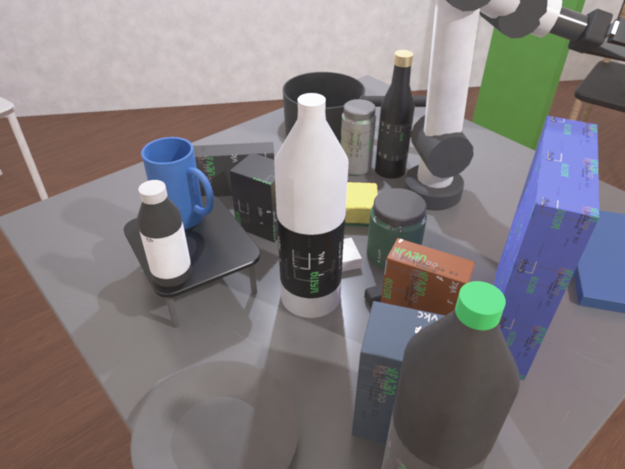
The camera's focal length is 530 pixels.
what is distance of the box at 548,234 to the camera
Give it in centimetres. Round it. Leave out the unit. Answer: 53
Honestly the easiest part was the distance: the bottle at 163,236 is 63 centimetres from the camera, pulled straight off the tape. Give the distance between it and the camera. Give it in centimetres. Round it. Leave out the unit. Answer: 63
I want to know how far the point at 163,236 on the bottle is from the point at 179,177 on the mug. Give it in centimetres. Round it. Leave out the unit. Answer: 12
